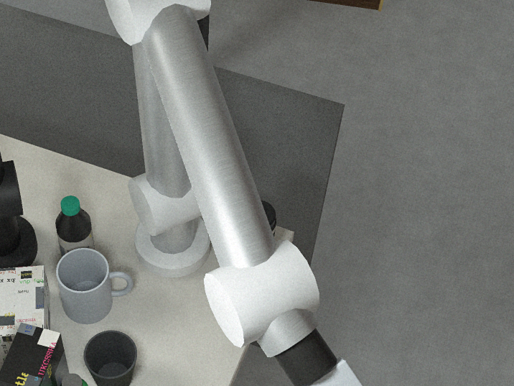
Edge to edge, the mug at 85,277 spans 0.12 metres.
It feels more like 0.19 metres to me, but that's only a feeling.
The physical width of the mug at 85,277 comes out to 0.12 metres.
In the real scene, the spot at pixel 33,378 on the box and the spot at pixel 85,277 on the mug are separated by 0.29 metres, point to point.
